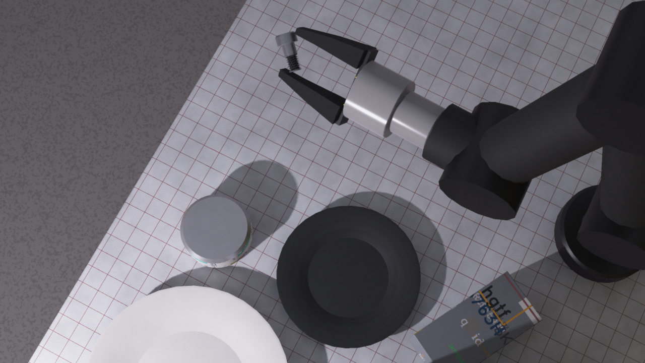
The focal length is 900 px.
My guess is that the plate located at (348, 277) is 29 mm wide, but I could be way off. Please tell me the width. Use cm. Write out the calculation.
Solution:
Depth ≈ 108.3 cm
Edges: (284, 244), (412, 309)
Span in the image = √((412 - 284)² + (309 - 244)²) = 144 px
Real span = depth · span in the image / focal length = 108.3 · 144 / 900 = 17.3 cm
